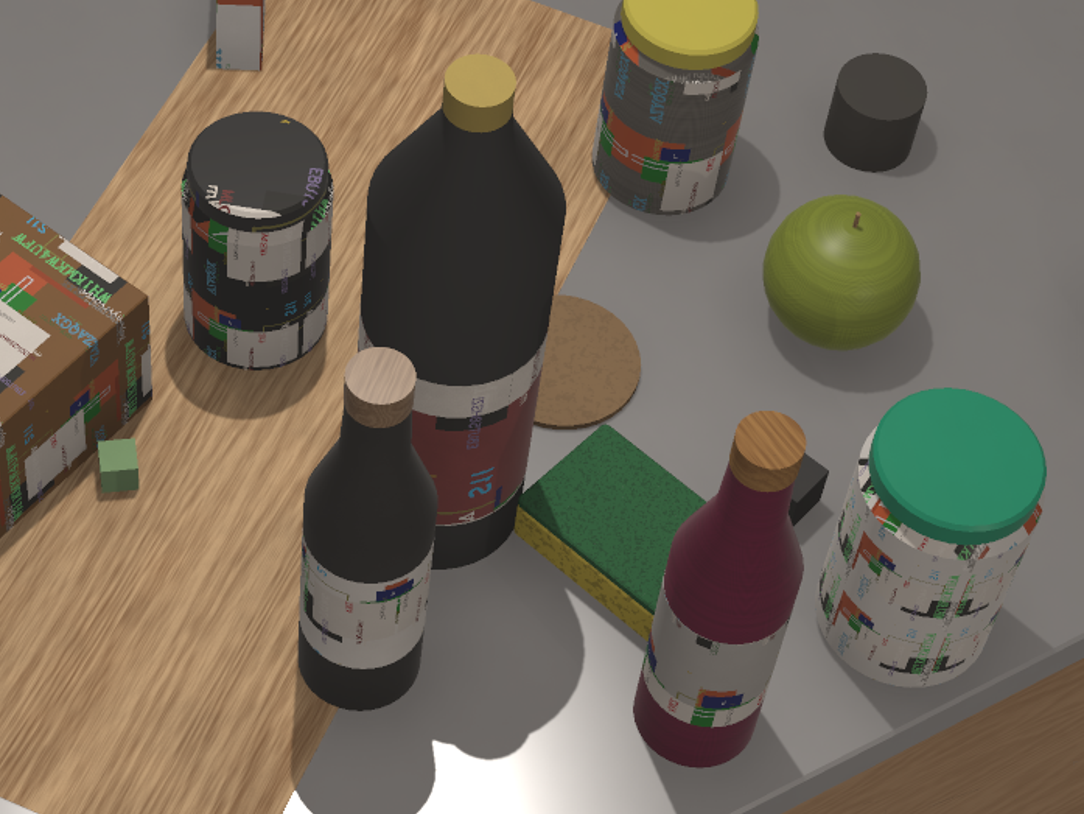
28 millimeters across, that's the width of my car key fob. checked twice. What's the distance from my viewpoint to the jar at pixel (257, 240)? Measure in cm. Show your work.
True span ≈ 7.4 cm
Endpoints: (182, 240), (330, 240)
Span in pixels = 330 − 182 = 148 px
Focal length ≈ 2710 px
Depth = focal length × true span ÷ span in pixels = 2710 × 7.4 ÷ 148 = 135.5 cm
